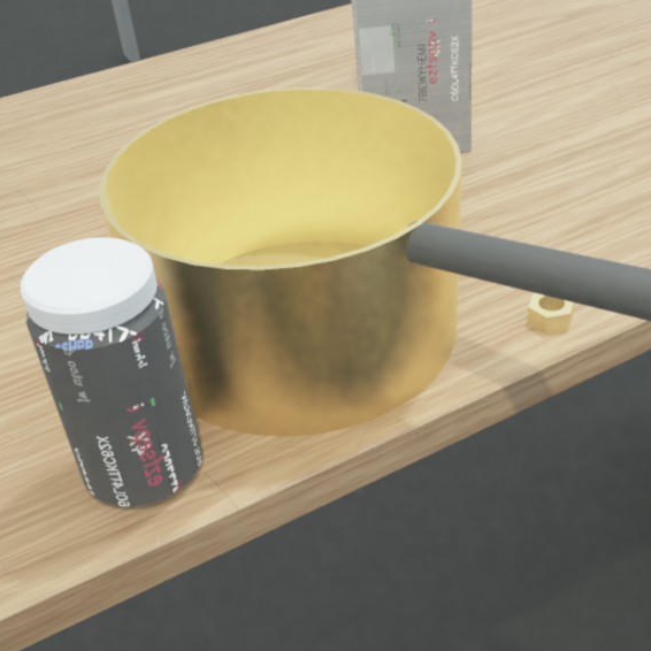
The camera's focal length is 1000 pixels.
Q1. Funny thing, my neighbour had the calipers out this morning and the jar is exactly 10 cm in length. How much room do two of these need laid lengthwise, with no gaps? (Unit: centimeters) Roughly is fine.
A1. 20 cm.

